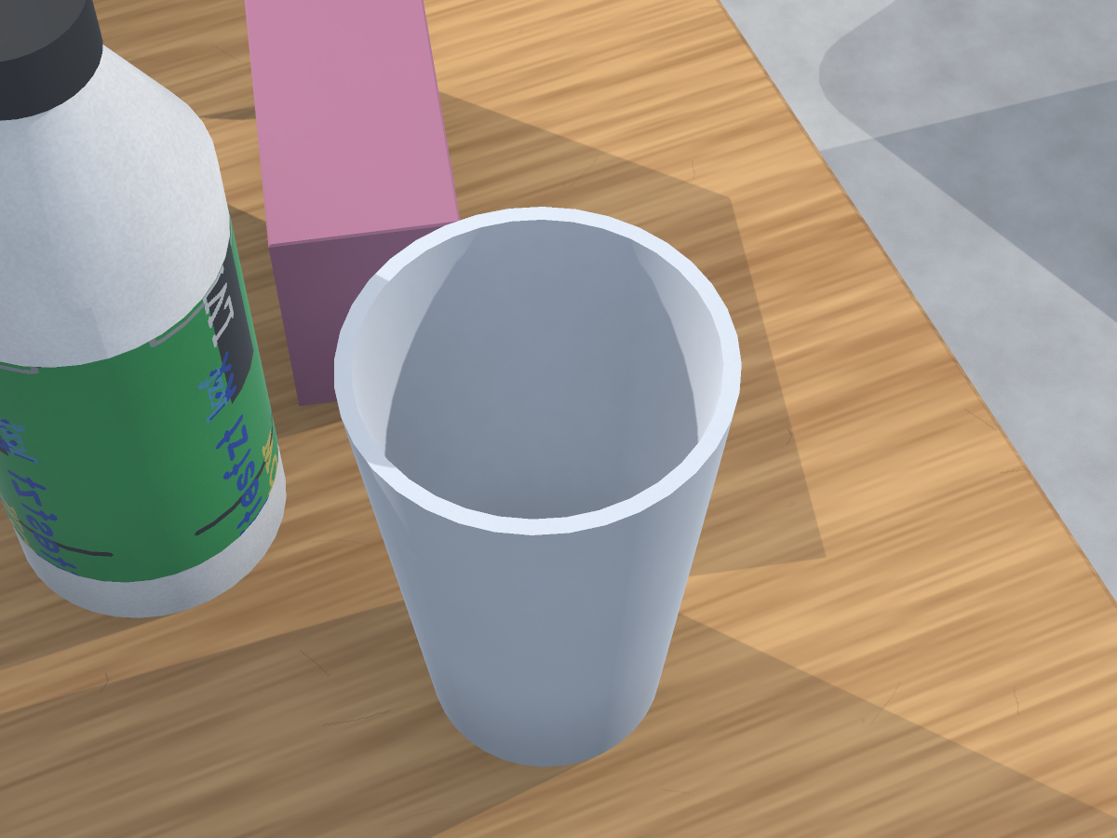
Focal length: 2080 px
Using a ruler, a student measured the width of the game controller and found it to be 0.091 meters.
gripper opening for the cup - 0.065 meters.
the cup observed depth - 0.409 meters.
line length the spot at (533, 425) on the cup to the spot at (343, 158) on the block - 0.076 meters.
